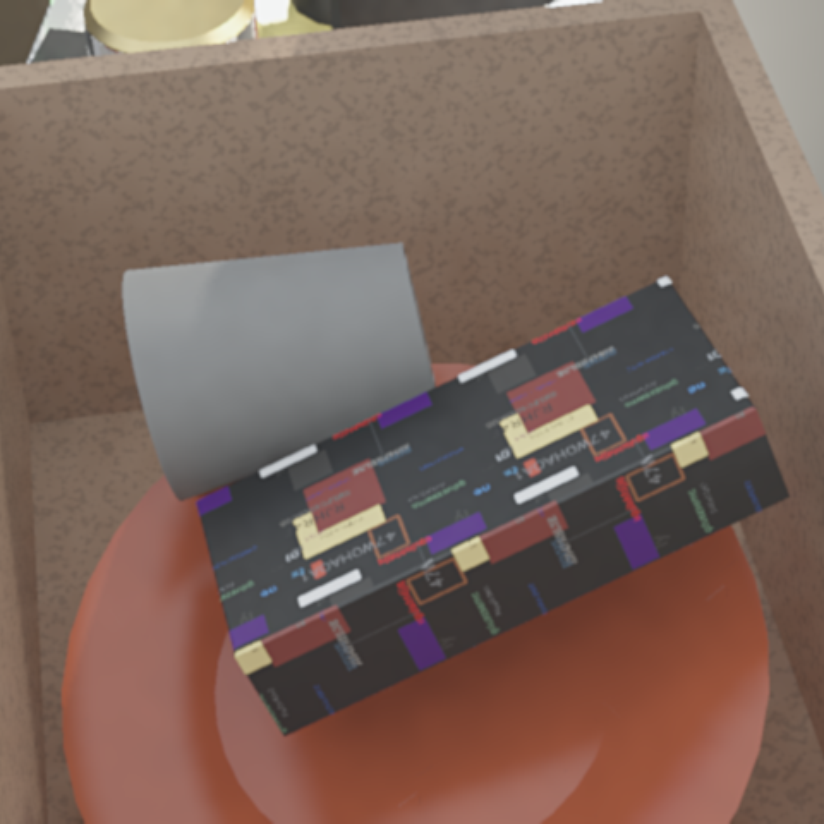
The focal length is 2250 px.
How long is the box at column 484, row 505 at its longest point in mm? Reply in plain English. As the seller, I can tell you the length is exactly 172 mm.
The true length of the box at column 484, row 505, not its pixel size, is 172 mm.
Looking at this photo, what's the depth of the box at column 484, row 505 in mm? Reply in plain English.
The box at column 484, row 505 is at a depth of 685 mm.
